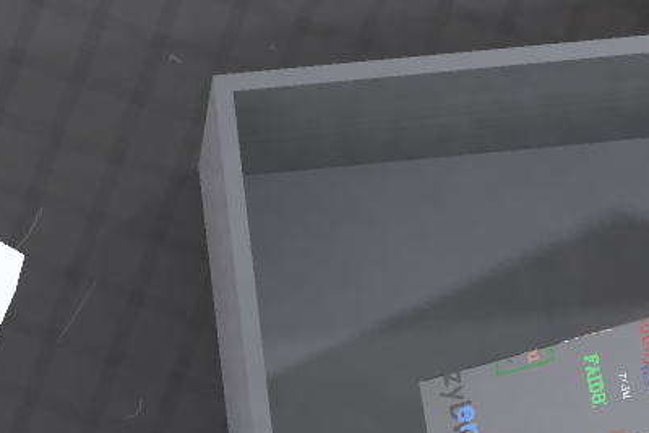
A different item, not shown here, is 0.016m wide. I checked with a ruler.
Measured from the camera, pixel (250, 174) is 1.4m away.
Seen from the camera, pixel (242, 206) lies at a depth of 1.3m.
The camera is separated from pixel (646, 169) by 1.4m.
